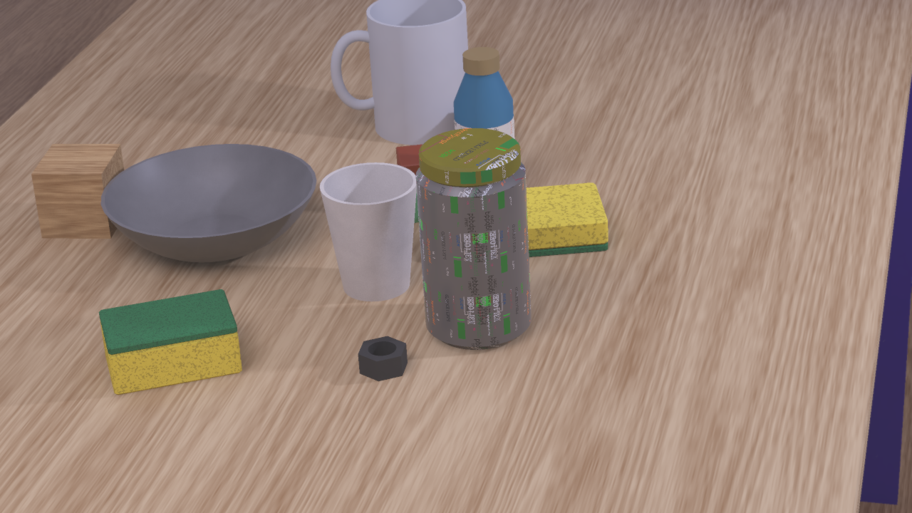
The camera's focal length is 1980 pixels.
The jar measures 0.08 metres across.
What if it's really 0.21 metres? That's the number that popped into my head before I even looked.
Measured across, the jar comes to 0.08 metres.
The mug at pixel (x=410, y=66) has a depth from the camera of 1.76 metres.
